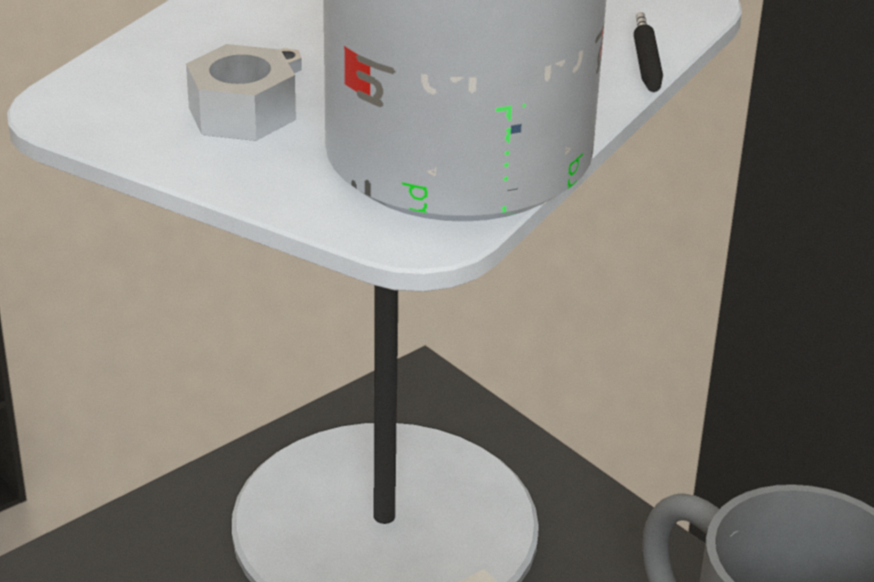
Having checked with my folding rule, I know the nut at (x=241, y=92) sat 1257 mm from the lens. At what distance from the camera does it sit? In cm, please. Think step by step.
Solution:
Distance from the camera ~ 125.7 cm (given)
There's nothing to calculate: the depth is 125.7 cm.
